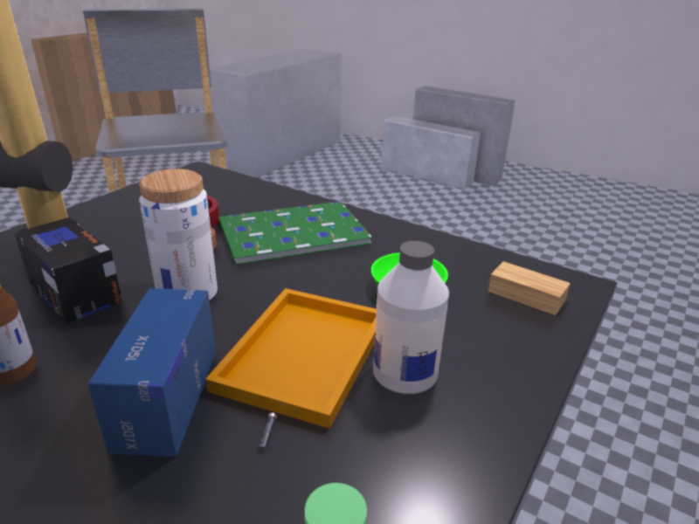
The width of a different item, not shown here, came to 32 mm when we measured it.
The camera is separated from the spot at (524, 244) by 2299 mm.
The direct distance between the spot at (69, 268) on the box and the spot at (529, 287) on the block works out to 513 mm.
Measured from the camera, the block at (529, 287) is 645 mm away.
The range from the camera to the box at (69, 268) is 580 mm.
